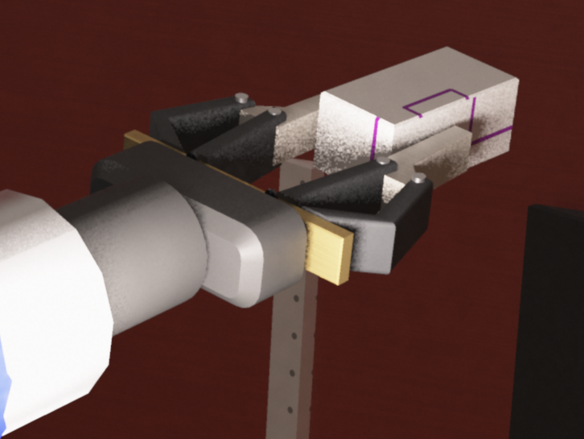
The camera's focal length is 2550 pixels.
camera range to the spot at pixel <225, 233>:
787 mm
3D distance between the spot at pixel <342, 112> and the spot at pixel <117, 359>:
2583 mm
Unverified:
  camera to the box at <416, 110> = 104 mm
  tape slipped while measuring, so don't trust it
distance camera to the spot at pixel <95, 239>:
760 mm
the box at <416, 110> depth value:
869 mm
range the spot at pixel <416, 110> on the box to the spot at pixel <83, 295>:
179 mm
